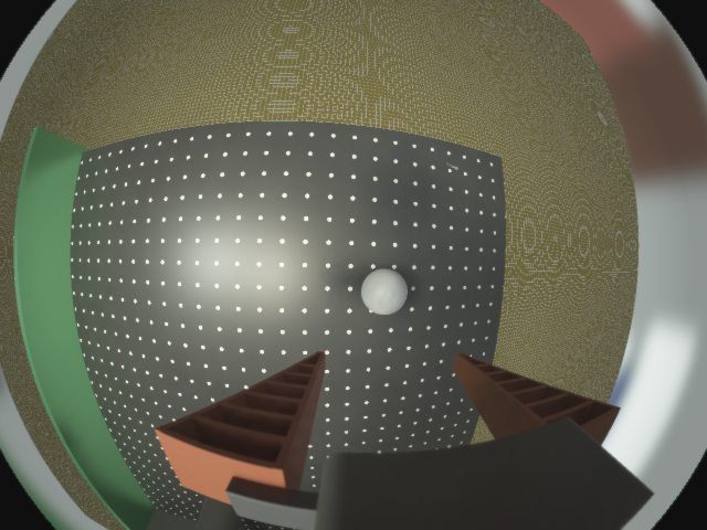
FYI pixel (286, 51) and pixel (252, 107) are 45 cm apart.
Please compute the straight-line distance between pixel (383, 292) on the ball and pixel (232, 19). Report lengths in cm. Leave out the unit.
199
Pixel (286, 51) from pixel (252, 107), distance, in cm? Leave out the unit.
45
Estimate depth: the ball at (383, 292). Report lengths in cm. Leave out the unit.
27
